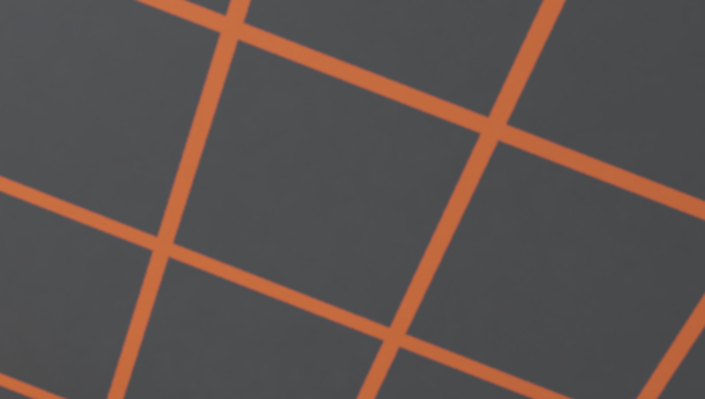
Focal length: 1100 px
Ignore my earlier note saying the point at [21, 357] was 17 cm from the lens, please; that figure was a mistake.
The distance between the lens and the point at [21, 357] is 20 cm.
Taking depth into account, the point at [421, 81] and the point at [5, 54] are 7 cm apart.
